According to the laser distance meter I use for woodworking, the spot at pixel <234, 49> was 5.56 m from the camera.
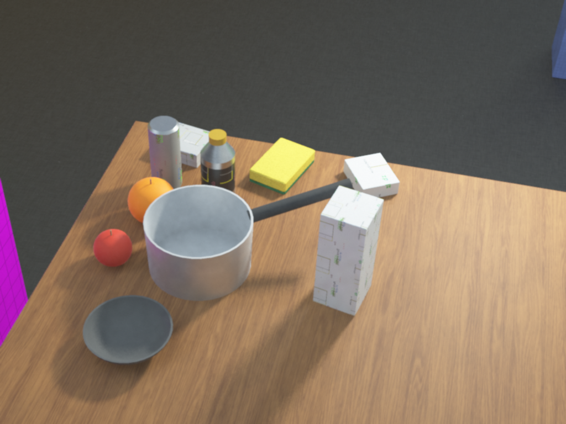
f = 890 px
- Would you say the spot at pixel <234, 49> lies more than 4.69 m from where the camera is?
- yes
